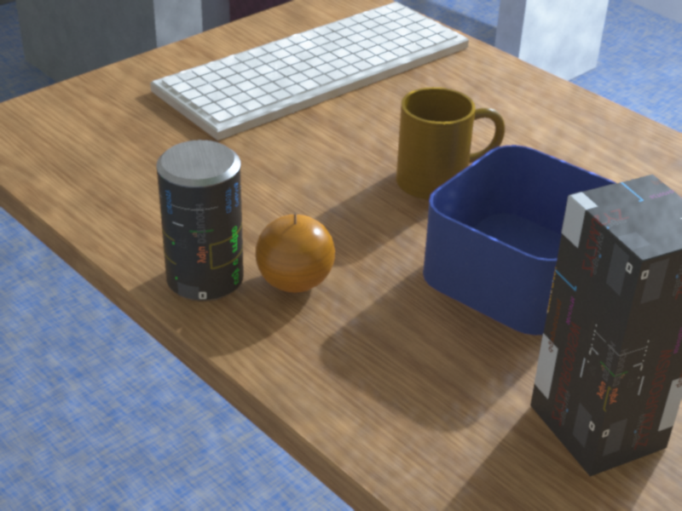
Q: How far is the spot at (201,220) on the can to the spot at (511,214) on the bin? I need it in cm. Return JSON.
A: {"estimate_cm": 31.6}
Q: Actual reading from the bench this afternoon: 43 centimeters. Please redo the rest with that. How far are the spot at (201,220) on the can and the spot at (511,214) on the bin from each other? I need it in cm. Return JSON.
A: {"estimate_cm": 43}
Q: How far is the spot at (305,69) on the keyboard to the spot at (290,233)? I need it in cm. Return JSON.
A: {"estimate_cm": 50.8}
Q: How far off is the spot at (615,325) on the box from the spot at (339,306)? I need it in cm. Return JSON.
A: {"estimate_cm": 38}
